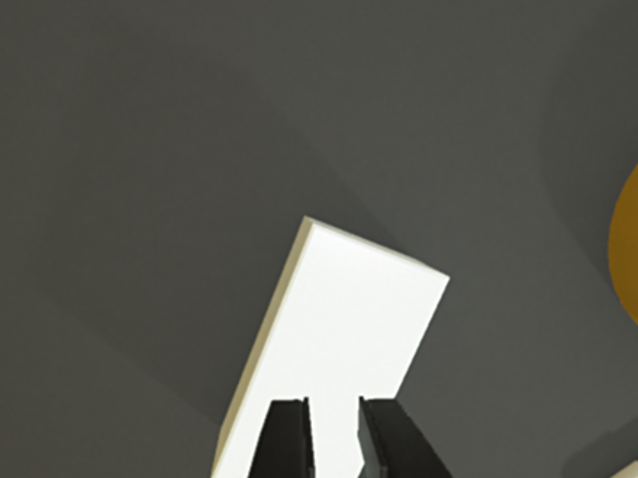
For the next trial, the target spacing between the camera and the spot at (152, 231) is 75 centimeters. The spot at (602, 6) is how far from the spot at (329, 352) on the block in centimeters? 16.7
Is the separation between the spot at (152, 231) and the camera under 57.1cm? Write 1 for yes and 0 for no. 1
